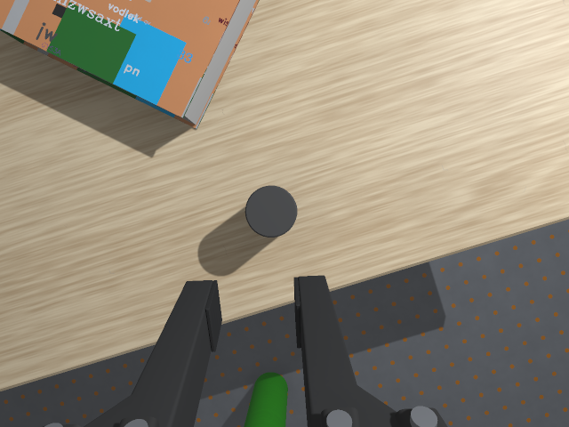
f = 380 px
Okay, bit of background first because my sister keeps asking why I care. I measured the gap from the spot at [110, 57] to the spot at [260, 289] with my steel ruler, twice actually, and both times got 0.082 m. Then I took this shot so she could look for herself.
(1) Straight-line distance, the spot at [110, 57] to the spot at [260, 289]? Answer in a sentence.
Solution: It comes to 0.082 m.
